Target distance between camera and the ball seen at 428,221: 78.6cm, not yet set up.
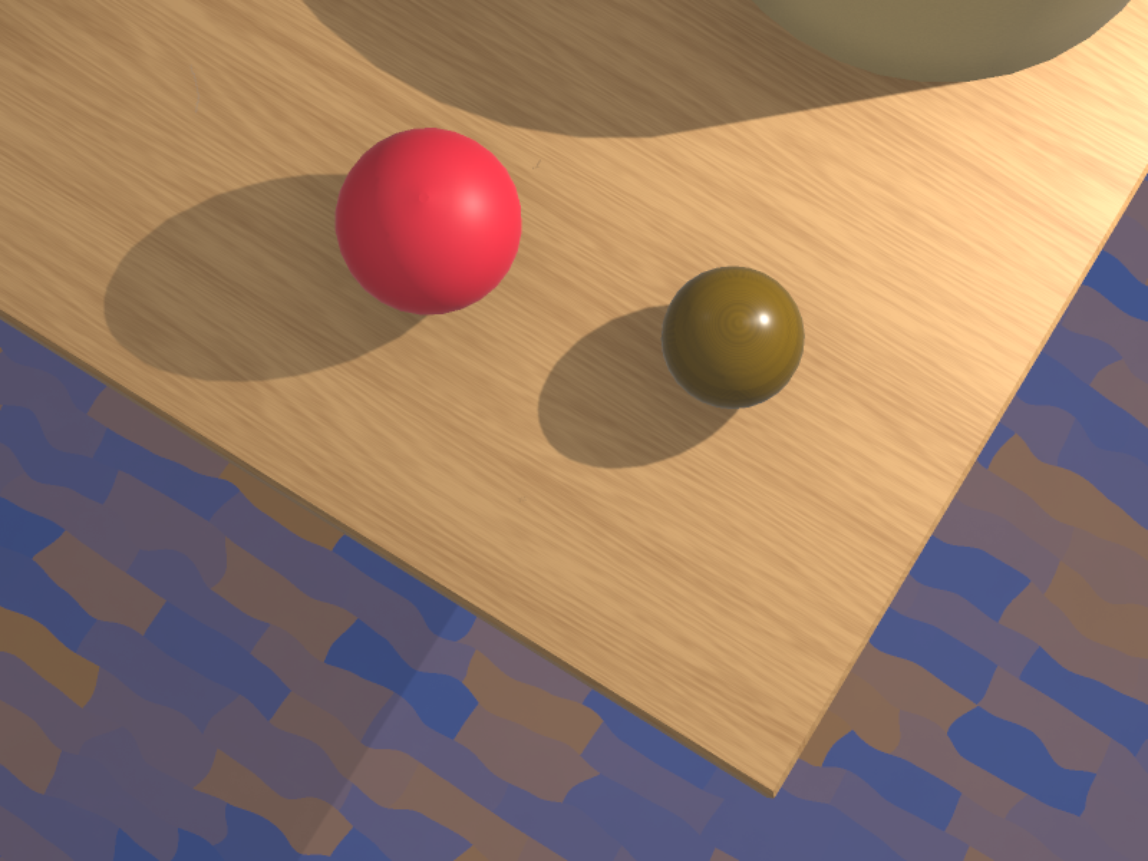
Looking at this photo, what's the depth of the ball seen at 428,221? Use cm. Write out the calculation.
Physical size ≈ 6.4 cm
Edges: (336, 220), (520, 220)
Apparent size = 520 − 336 = 184 px
Focal length ≈ 2180 px
Distance = focal length × physical size / apparent size = 2180 × 6.4 / 184 = 75.8 cm
